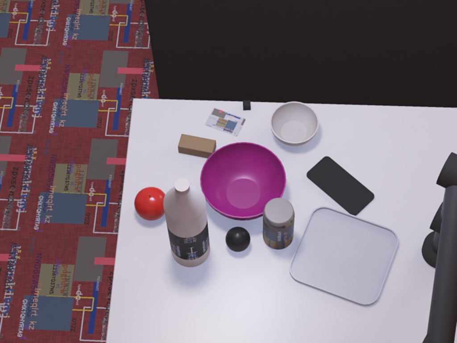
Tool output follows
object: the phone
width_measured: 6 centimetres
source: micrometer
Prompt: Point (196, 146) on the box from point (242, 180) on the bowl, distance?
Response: 11 centimetres

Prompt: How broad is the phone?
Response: 6 centimetres

